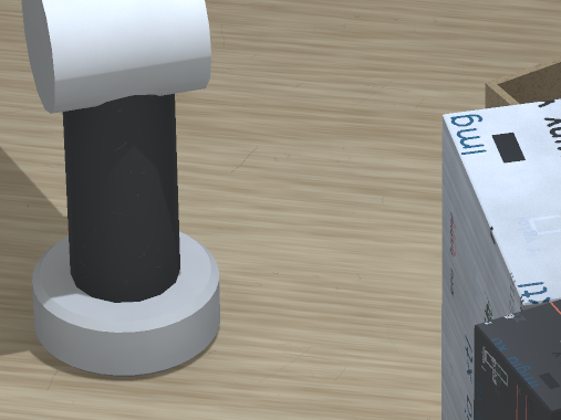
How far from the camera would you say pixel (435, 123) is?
2.81 m
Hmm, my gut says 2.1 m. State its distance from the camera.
2.81 m
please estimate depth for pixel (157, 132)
2.57 m
